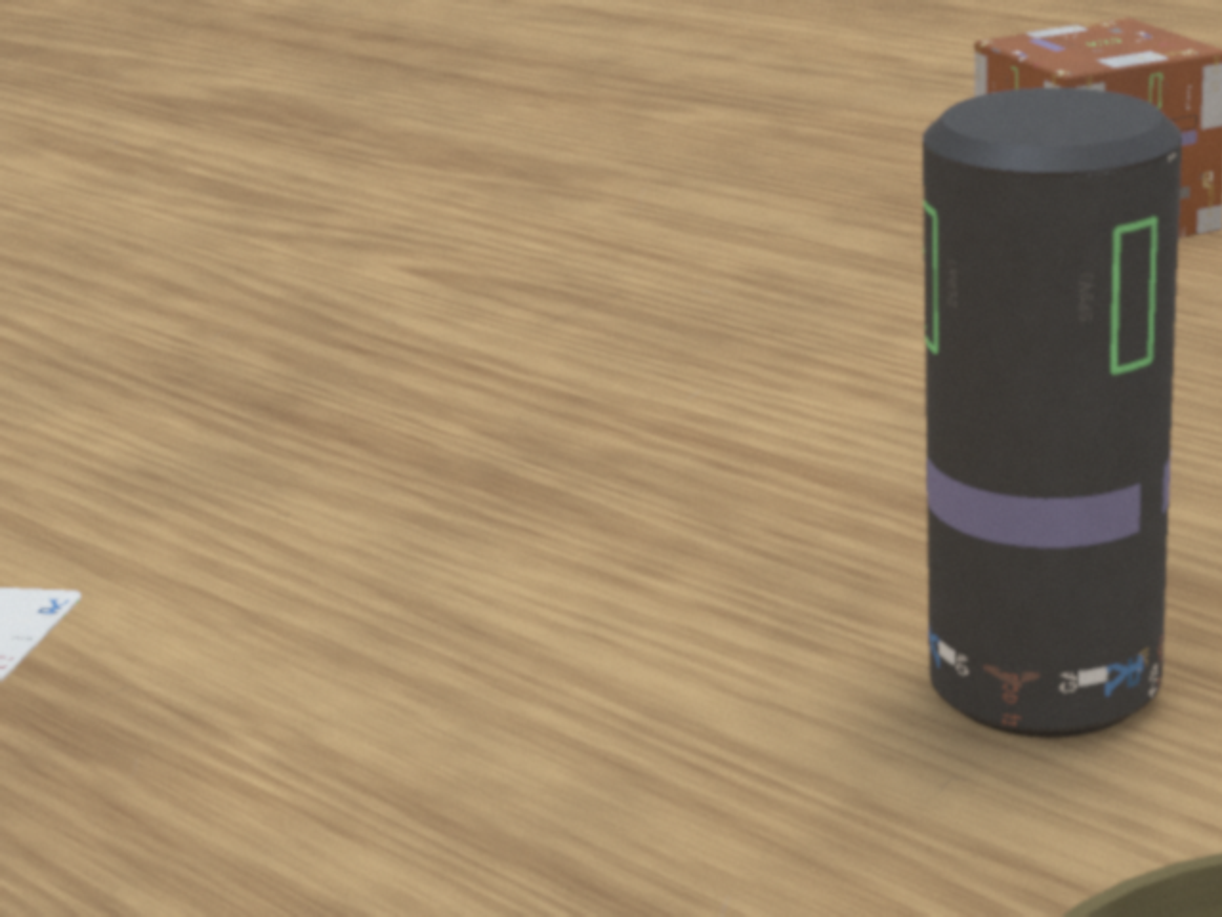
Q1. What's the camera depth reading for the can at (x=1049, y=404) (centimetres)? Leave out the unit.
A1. 45.5

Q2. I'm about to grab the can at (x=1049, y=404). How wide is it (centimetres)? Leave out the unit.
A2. 5.1

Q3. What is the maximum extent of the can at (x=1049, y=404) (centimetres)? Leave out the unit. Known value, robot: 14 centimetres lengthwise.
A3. 14

